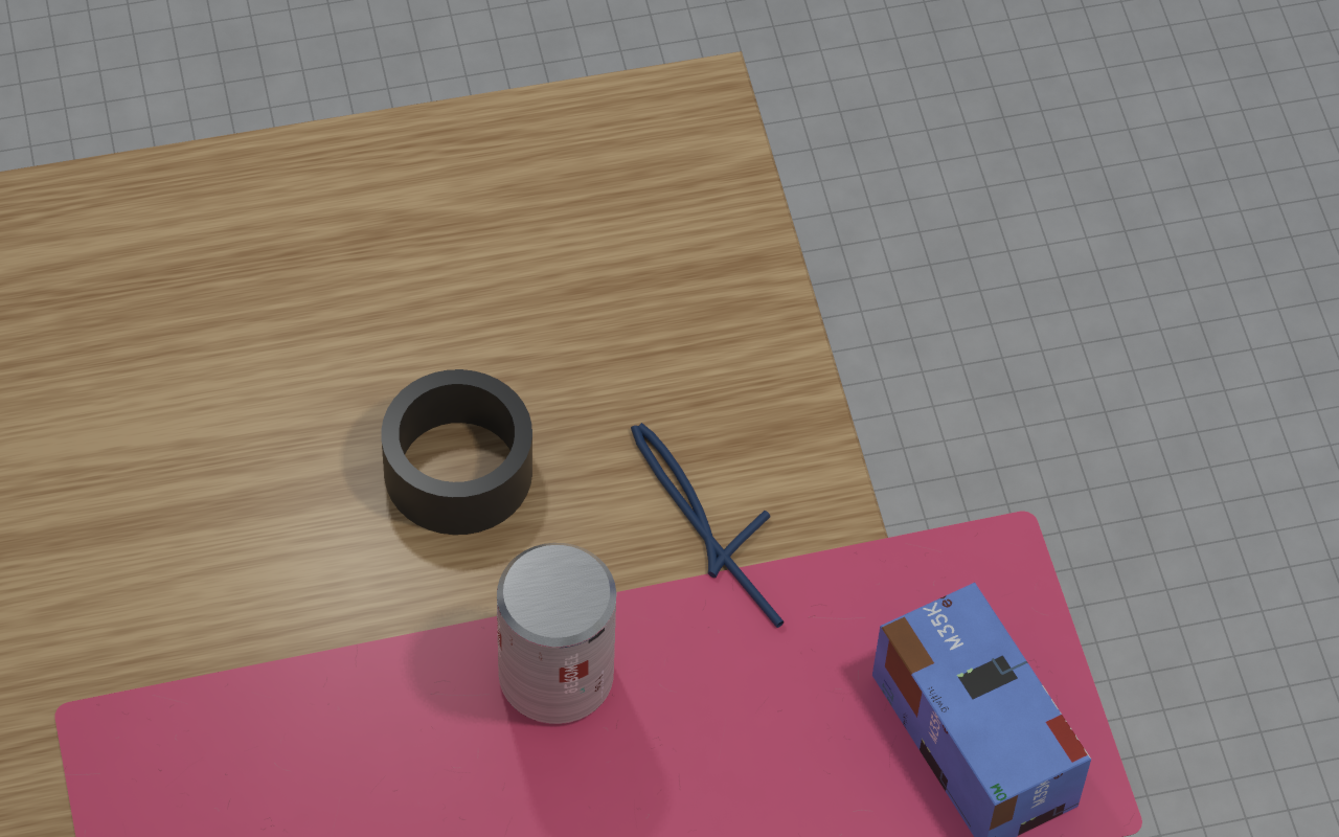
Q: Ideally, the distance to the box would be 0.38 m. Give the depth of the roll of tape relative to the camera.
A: 2.4 m
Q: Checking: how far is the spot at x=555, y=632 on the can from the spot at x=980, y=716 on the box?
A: 0.27 m
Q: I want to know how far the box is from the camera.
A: 2.23 m
